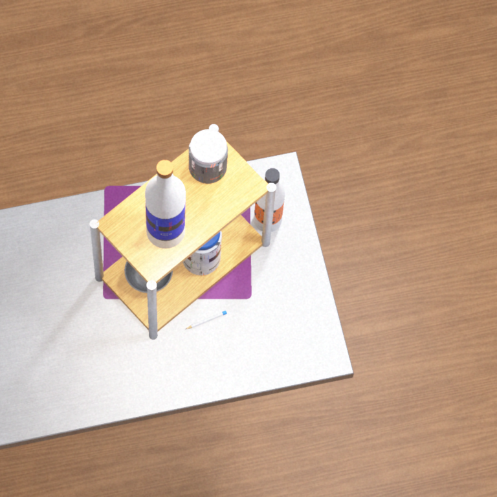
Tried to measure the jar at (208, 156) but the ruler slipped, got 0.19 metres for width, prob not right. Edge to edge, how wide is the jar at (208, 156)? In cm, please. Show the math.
Distance ≈ 401.2 cm
Edges: (189, 156), (227, 156)
Span in the image = 227 − 189 = 38 px
Focal length ≈ 2070 px
Physical span = distance × span in the image / focal length = 401.2 × 38 / 2070 = 7.4 cm
